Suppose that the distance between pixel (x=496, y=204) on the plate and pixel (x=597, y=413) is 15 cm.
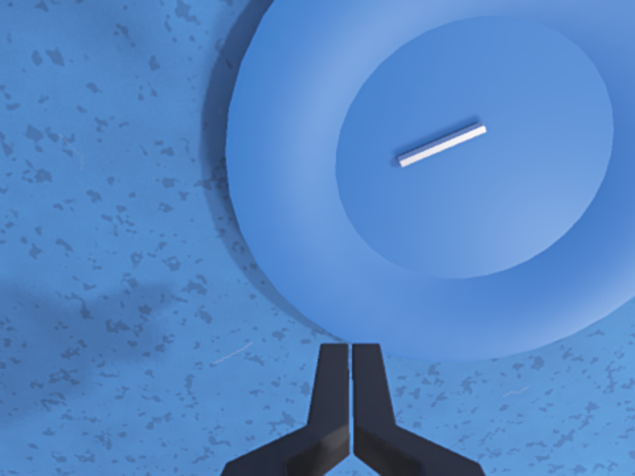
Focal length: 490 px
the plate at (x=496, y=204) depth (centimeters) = 20
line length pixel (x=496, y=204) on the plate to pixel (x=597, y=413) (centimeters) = 15
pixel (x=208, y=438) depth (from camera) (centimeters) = 28
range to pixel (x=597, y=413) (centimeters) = 27
